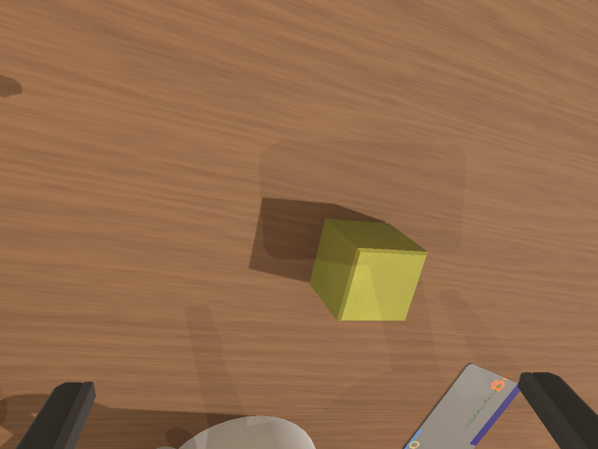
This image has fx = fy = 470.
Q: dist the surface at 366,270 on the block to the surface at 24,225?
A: 12.9 cm
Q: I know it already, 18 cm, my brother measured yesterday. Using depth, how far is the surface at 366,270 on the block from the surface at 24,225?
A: 18 cm
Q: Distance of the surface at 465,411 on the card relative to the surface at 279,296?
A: 22 cm
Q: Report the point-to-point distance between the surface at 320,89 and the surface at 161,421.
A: 23.4 cm
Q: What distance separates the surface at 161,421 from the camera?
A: 30.8 cm
